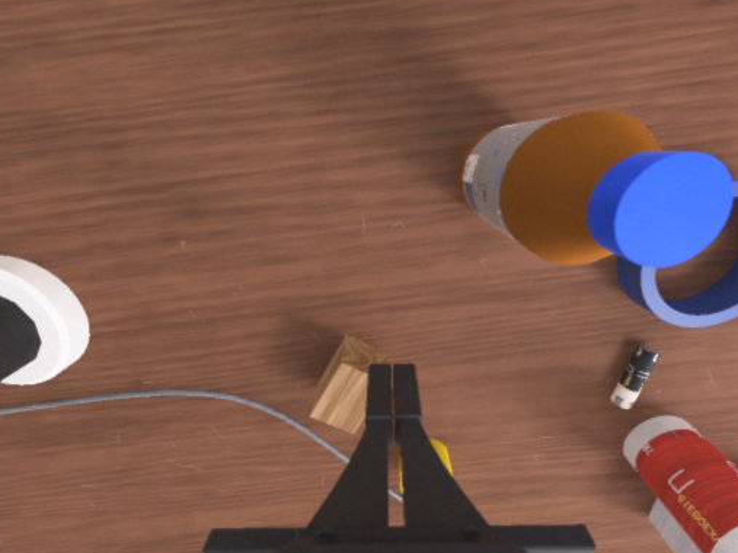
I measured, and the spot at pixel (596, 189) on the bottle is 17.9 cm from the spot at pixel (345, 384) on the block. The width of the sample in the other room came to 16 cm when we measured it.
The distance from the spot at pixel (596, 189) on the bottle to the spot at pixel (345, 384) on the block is 17.9 cm.
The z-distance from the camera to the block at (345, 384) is 22.6 cm.
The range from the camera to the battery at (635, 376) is 24.6 cm.
